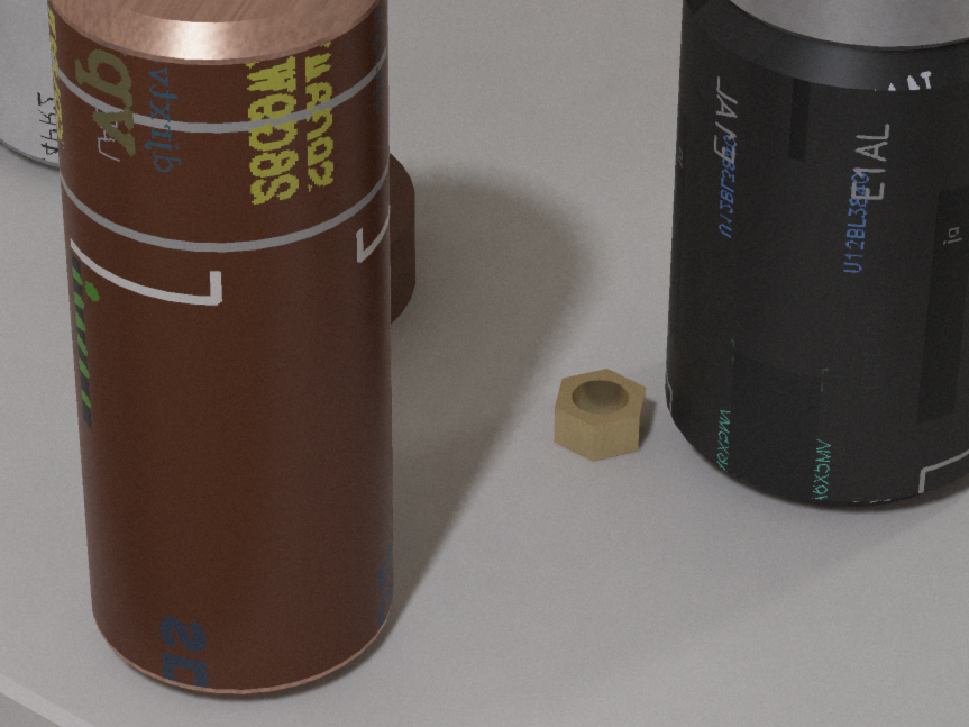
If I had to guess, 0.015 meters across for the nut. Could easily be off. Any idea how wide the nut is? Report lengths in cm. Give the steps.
Depth ≈ 68.1 cm
Endpoints: (554, 413), (643, 417)
Span in the image = √((643 - 554)² + (417 - 413)²) = 89 px
Focal length ≈ 3650 px
Actual span = depth × span in the image / focal length = 68.1 × 89 / 3650 = 1.7 cm
